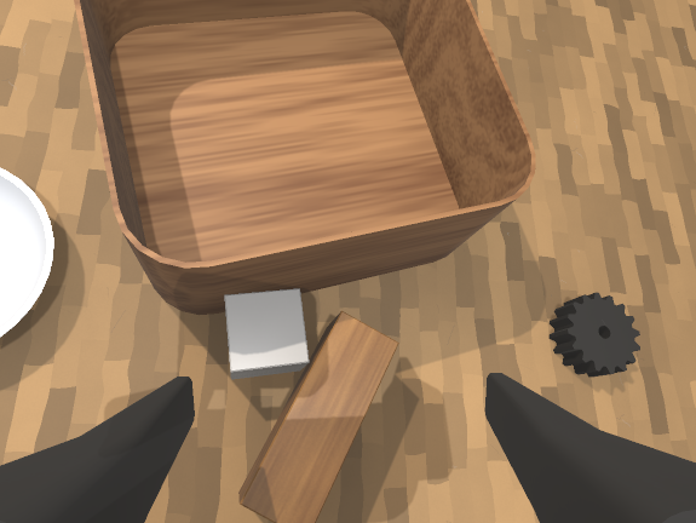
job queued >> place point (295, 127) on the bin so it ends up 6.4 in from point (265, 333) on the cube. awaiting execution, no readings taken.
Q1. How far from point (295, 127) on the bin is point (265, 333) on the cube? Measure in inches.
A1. 4.9 in

